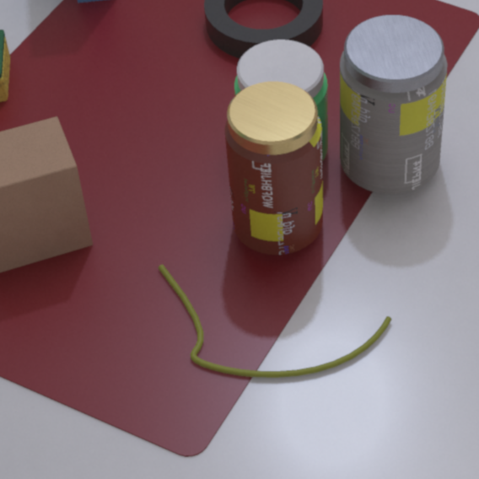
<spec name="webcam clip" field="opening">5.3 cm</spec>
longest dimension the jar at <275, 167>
About 14.7 cm.
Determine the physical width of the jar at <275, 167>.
About 7.4 cm.
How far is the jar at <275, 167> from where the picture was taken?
About 109.6 cm.
